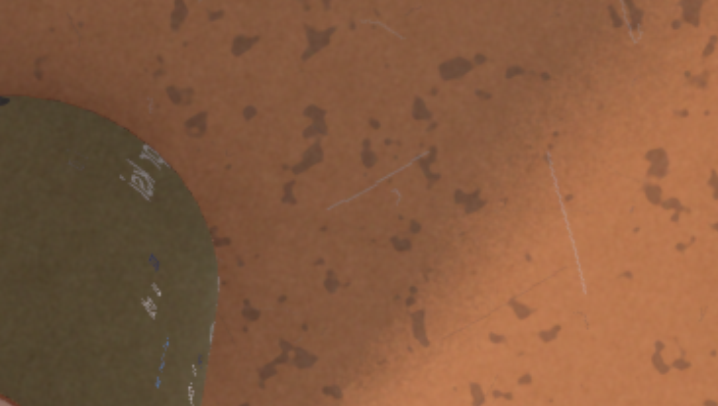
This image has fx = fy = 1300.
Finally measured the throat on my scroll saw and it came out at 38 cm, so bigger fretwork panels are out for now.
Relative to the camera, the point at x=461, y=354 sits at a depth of 26.4 cm.
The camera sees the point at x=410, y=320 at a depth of 26.1 cm.
